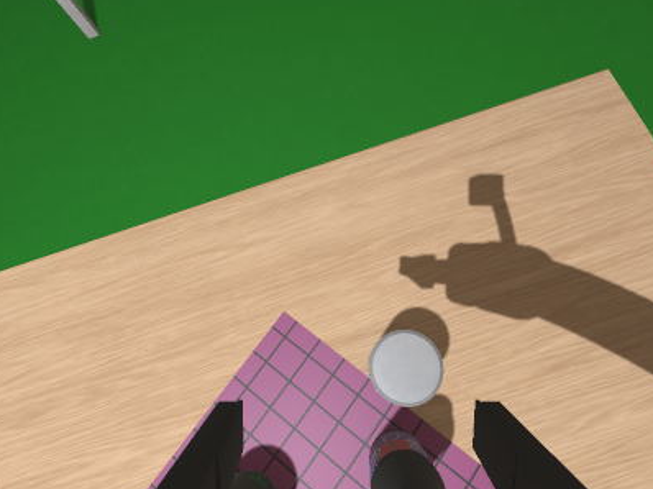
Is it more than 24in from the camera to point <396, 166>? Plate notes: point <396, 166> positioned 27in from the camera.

yep

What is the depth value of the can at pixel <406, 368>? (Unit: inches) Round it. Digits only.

19

